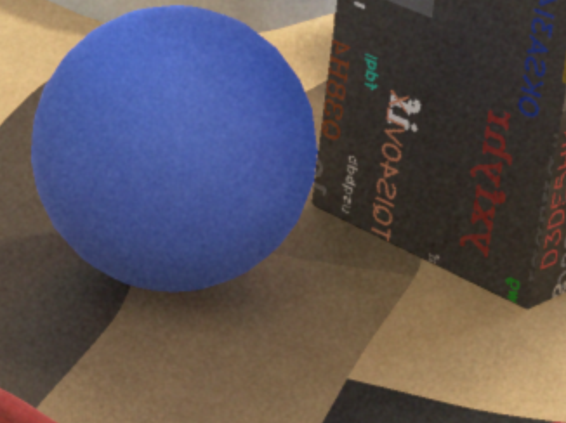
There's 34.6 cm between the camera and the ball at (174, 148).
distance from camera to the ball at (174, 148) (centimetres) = 34.6
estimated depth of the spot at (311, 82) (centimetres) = 46.7
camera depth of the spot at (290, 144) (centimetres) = 35.6
